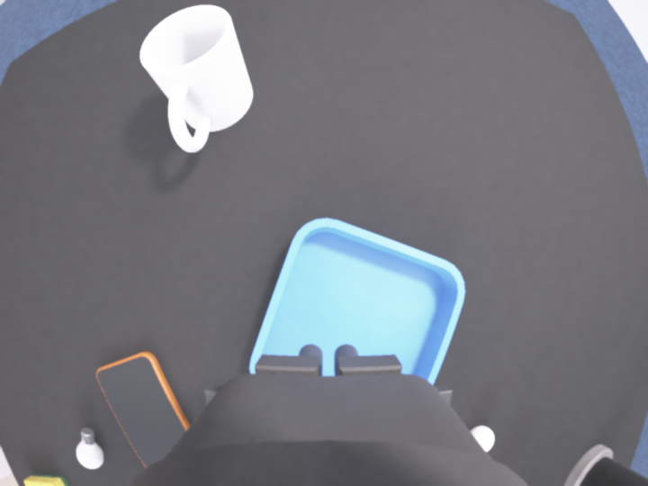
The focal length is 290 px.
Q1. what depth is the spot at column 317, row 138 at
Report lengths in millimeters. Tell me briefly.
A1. About 229mm.

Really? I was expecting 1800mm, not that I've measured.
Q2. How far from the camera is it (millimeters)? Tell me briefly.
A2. The depth is 229mm.

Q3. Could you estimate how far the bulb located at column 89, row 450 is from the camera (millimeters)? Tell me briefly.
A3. Roughly 168mm from the viewpoint.

